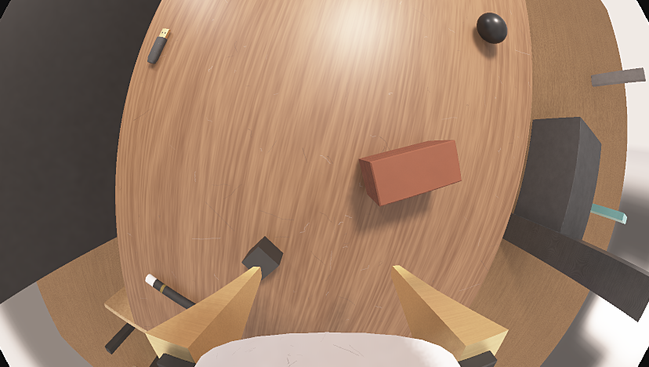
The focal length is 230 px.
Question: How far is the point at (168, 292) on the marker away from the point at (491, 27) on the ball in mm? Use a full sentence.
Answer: The straight-line distance between the point at (168, 292) on the marker and the point at (491, 27) on the ball is 501 mm.

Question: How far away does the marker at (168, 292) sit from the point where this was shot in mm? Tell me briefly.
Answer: The depth of the marker at (168, 292) is 221 mm.

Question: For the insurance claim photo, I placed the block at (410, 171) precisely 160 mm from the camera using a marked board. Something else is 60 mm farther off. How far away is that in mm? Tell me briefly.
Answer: Going by the figure you gave, it's 220 mm.

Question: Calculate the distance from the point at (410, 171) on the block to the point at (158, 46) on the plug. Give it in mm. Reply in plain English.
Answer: Straight-line distance, the point at (410, 171) on the block to the point at (158, 46) on the plug: 291 mm.

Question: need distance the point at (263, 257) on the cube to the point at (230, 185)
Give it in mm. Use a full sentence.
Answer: The point at (263, 257) on the cube and the point at (230, 185) are 77 mm apart.

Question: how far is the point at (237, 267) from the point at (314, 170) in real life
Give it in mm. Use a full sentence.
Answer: In the real scene, the point at (314, 170) and the point at (237, 267) are separated by 135 mm, point to point.

